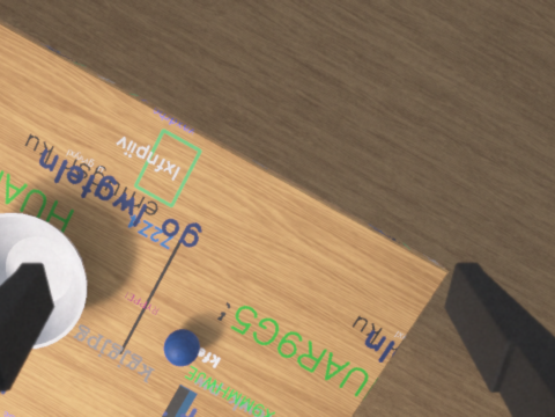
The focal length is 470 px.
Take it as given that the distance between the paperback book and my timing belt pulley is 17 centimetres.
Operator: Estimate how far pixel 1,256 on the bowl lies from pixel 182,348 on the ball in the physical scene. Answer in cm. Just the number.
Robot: 19.1
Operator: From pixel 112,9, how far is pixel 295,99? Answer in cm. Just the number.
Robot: 57.2
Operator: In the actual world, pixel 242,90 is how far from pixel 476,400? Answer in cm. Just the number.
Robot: 116.1
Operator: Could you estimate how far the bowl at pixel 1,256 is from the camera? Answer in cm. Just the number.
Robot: 42.6
